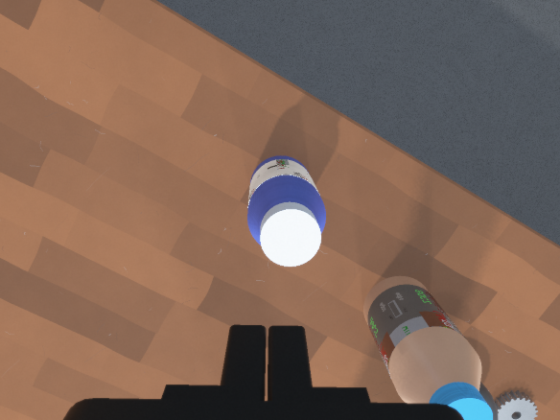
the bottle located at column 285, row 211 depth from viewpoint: 21.5 cm
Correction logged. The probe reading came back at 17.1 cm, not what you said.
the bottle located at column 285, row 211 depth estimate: 17.1 cm
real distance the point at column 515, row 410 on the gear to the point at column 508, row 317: 6.9 cm
